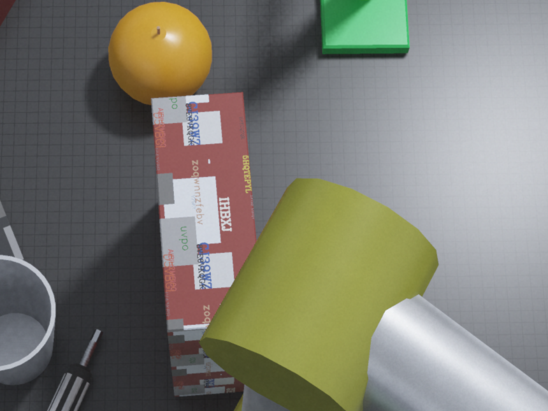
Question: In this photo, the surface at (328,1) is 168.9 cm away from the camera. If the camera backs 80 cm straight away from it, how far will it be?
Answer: 248.9 cm

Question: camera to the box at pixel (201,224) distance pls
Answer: about 131.9 cm

